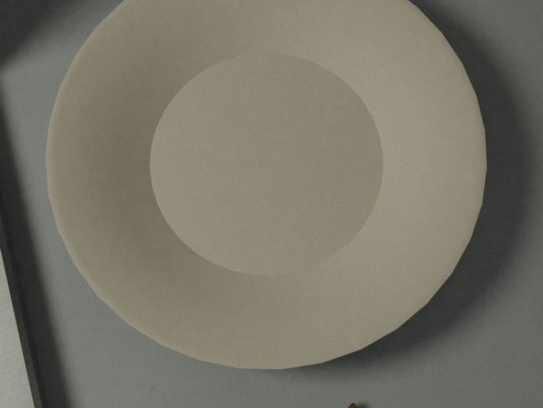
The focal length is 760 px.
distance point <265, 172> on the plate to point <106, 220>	63 mm.
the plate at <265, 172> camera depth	293 mm.
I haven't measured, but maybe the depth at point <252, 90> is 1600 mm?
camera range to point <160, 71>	299 mm.
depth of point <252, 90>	301 mm.
